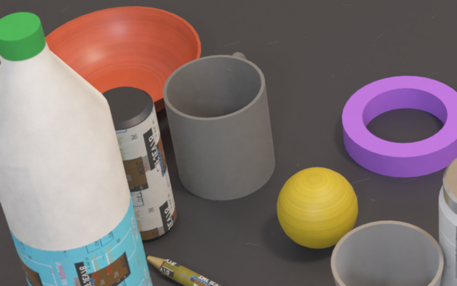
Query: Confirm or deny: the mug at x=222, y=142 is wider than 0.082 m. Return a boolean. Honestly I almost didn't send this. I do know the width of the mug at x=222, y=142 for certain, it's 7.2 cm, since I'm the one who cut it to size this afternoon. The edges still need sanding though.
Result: False.
